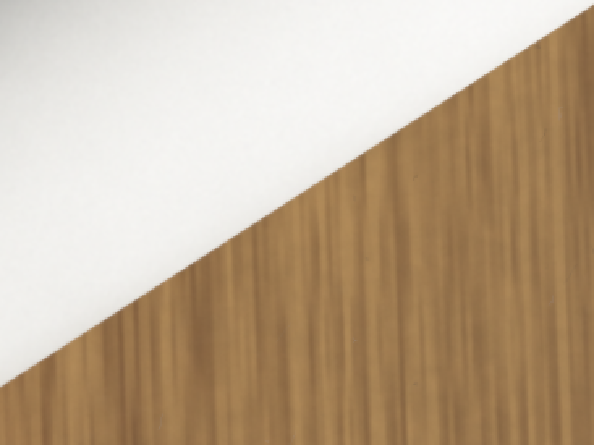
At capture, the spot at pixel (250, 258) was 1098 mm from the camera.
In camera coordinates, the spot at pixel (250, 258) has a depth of 1098 mm.
